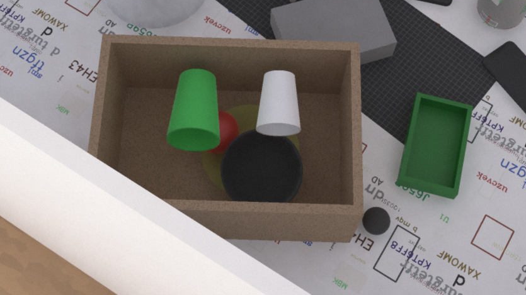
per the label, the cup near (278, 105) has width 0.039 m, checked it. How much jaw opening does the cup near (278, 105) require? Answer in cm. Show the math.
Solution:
Physical size ≈ 3.9 cm (as stated)
So the width is 3.9 cm.
